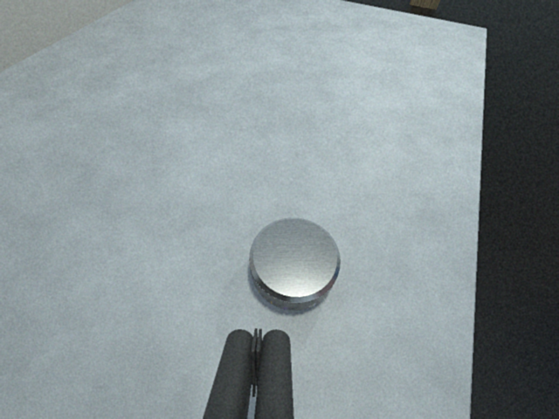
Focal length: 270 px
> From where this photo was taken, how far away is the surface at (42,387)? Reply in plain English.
About 0.222 metres.
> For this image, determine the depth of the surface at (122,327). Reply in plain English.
0.248 metres or so.
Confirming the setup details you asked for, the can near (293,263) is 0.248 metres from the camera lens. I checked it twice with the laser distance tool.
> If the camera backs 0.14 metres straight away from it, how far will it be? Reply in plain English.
Going by the figure you gave, it's 0.388 metres.
